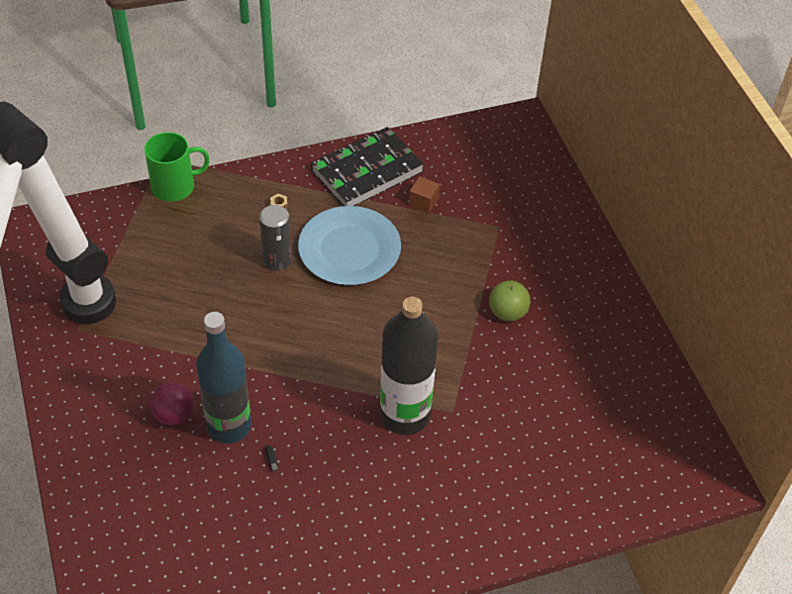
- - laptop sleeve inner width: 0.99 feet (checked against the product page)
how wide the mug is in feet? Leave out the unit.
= 0.4
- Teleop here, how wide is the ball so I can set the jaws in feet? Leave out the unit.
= 0.2
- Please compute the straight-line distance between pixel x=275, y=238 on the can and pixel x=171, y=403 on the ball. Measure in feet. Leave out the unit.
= 1.2
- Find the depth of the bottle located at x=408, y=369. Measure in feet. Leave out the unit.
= 6.5
